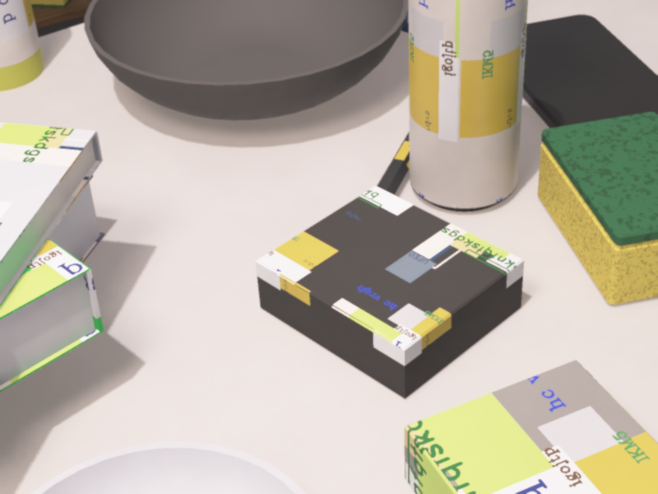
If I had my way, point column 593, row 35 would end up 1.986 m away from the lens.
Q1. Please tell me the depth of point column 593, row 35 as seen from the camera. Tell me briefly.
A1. Roughly 0.693 m from the viewpoint.

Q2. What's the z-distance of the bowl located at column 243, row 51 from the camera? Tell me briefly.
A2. Maybe 0.707 m.

